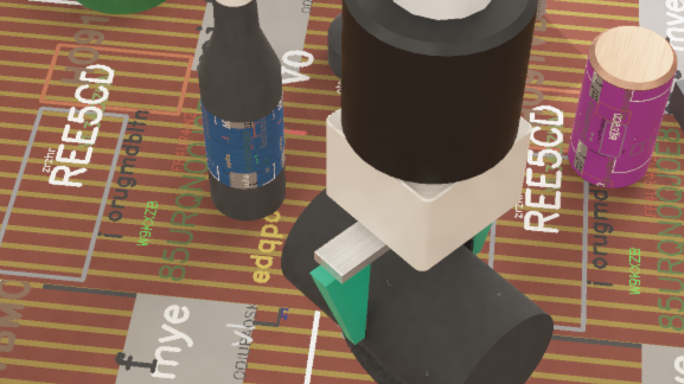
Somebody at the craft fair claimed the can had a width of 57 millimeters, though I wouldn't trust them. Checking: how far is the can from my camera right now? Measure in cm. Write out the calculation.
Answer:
True span ~ 6.4 cm
Endpoints: (578, 98), (662, 116)
Apparent span = sqrt((662 - 578)**2 + (116 - 98)**2) = 86 px
Focal length ~ 1430 px
Depth = focal length * true span / apparent span = 1430 * 6.4 / 86 = 106.4 cm
